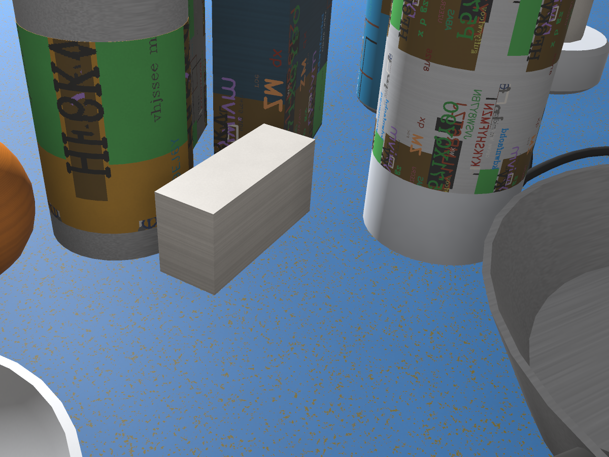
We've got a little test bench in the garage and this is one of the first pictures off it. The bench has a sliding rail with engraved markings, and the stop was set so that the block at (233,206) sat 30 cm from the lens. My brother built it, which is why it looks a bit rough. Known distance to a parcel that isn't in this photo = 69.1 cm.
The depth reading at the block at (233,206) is 30 cm.
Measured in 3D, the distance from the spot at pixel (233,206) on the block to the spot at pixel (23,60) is 11.2 cm.
